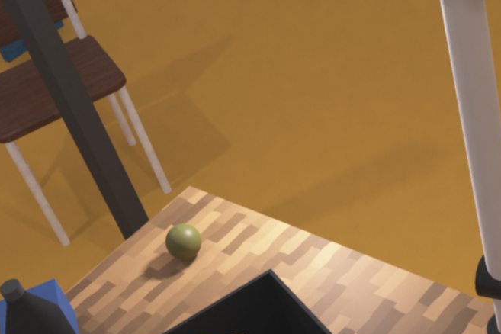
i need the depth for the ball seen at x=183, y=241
about 178 centimeters
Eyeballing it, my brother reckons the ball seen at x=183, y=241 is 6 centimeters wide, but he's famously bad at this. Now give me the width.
about 7 centimeters
